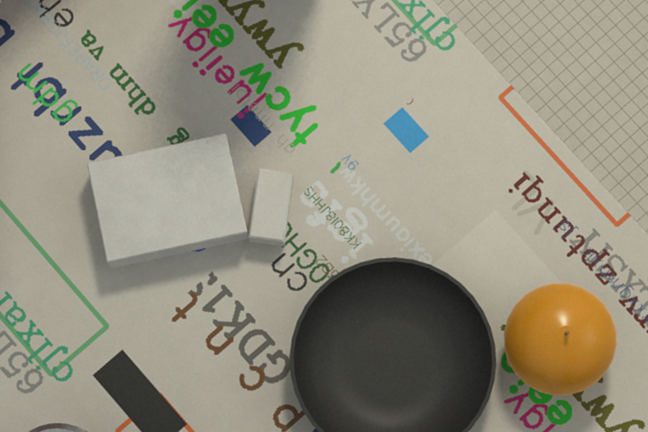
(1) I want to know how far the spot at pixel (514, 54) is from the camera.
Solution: 2.36 meters.
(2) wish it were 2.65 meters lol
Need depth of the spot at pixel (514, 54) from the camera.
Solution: 2.36 meters.
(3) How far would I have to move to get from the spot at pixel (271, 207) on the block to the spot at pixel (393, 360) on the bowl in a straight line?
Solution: 0.15 meters.
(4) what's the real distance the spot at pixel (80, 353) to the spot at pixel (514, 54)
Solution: 0.96 meters.
